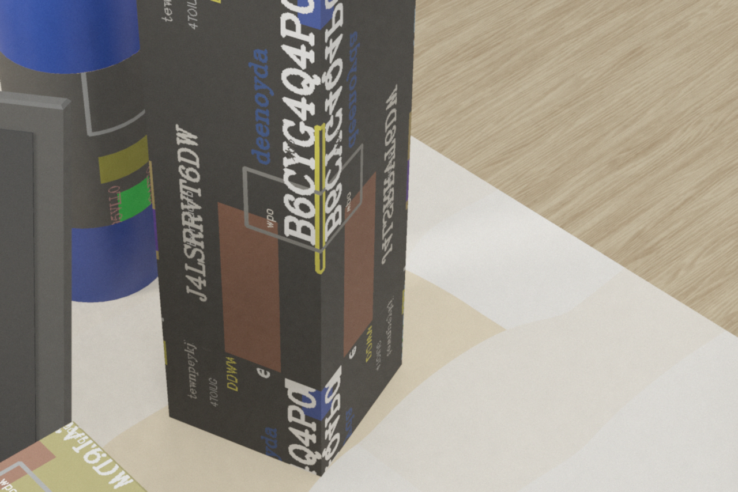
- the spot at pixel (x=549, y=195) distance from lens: 2131 mm
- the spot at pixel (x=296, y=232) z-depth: 612 mm
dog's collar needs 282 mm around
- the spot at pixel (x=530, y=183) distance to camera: 2147 mm
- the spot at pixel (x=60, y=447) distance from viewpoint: 398 mm
